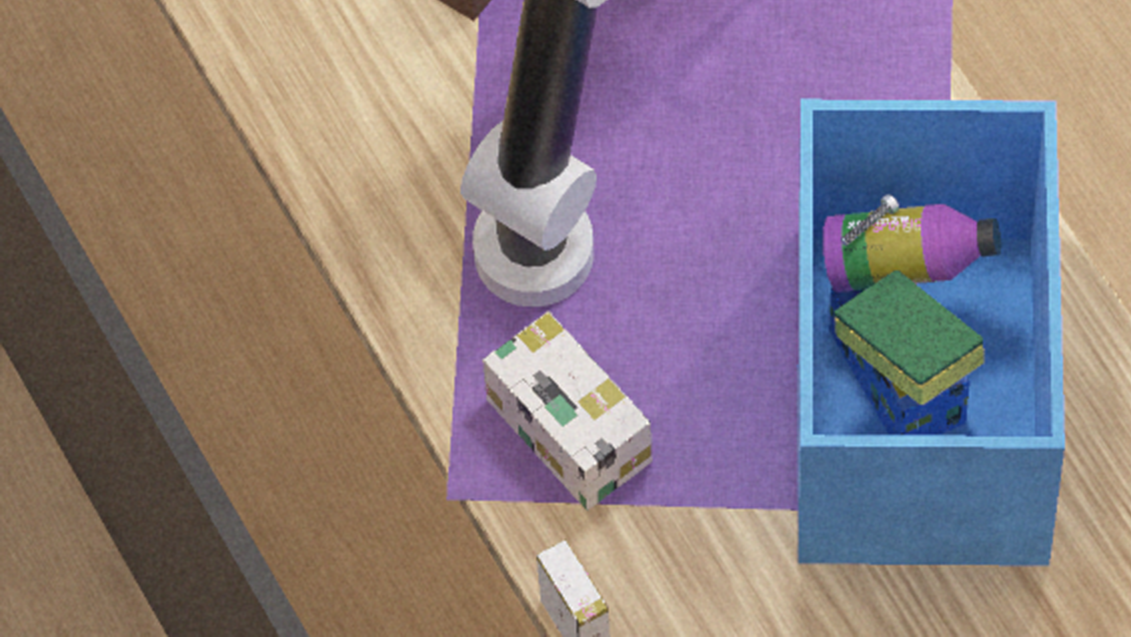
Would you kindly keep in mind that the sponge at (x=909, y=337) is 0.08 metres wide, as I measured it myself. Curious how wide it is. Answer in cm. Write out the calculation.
True size ≈ 8.0 cm (your figure)
So the width is 8.0 cm.
